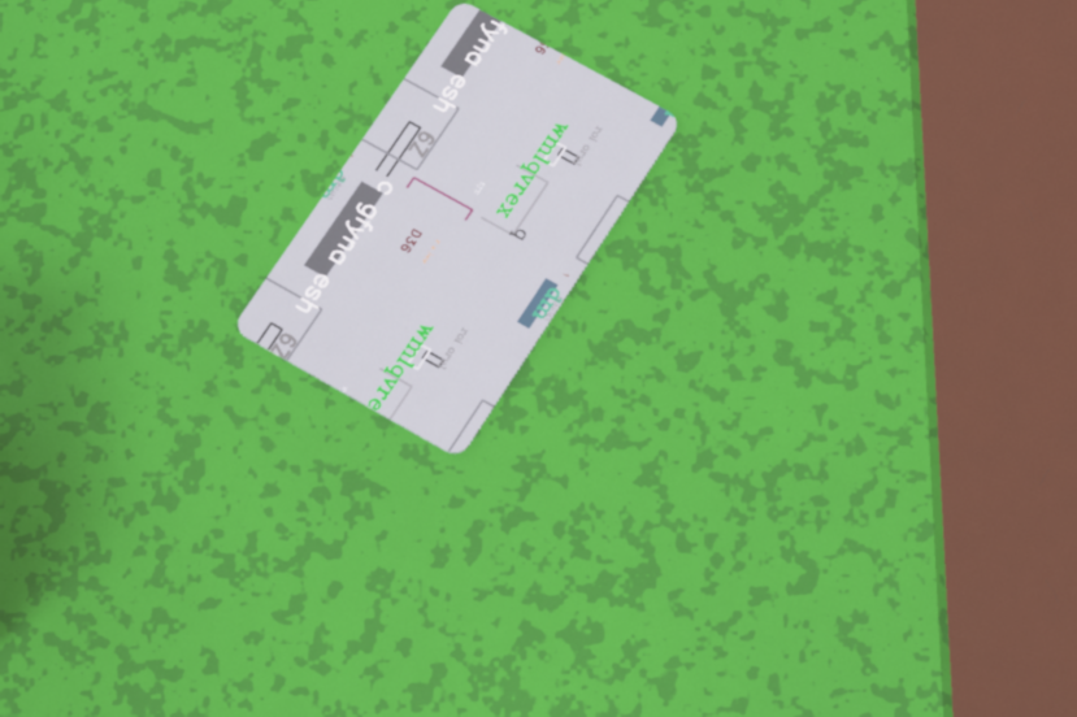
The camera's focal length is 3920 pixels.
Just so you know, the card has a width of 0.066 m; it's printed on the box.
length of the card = 0.105 m
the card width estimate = 0.066 m
